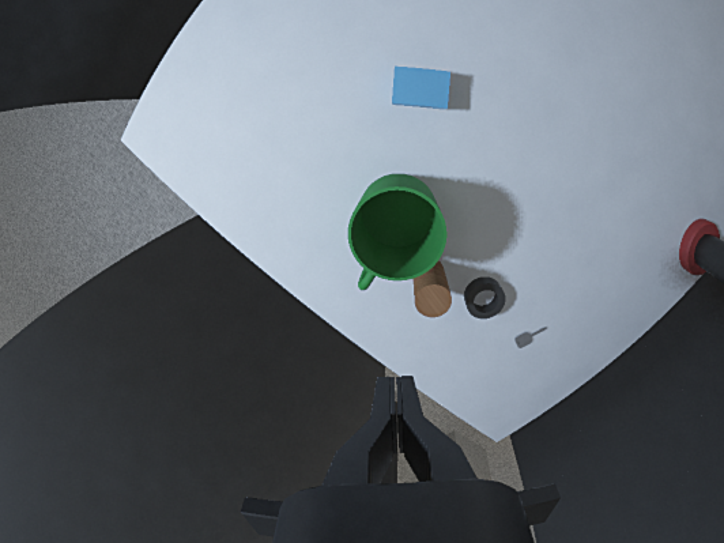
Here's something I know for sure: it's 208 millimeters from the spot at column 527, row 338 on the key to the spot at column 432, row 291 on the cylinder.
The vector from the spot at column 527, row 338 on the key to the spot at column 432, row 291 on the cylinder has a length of 208 millimeters.
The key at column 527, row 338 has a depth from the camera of 444 millimeters.
